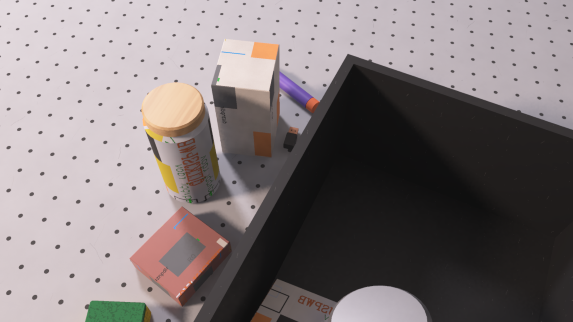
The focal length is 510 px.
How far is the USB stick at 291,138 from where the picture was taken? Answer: 67.4 centimetres
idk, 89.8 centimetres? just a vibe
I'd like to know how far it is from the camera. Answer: 67.4 centimetres
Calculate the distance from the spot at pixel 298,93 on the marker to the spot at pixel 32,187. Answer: 36.5 centimetres
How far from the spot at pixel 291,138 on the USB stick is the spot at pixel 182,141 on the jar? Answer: 19.2 centimetres
